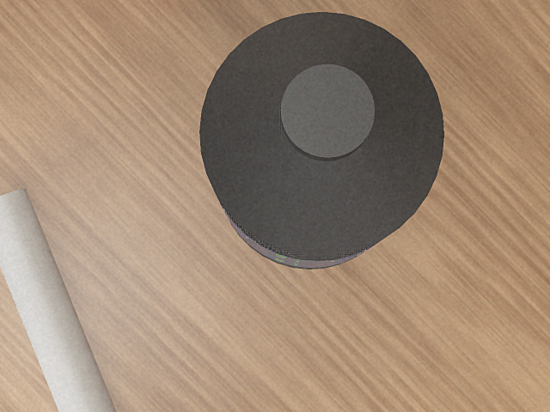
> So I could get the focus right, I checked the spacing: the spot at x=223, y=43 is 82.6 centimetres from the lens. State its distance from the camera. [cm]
82.6 centimetres.
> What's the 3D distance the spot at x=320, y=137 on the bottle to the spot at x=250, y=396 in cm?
About 28.8 centimetres.
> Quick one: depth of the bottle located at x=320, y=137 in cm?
About 54.8 centimetres.
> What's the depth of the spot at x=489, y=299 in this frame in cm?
About 82 centimetres.
